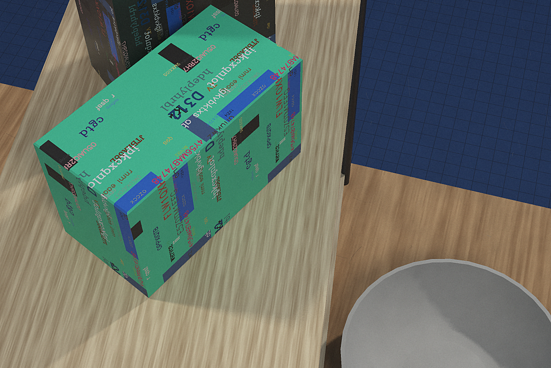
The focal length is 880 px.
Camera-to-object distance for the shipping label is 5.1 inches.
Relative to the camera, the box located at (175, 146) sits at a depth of 16 inches.
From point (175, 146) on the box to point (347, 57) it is 7 inches.
